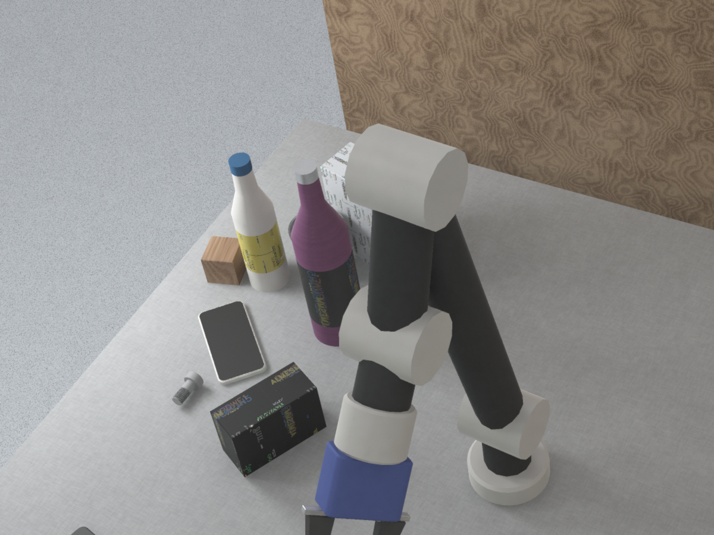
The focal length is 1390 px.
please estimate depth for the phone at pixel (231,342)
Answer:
roughly 1.95 m
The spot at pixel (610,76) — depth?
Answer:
roughly 2.05 m
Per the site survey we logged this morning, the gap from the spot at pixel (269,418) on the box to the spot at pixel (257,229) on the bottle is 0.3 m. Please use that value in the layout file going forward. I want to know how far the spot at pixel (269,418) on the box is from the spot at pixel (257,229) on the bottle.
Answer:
0.3 m
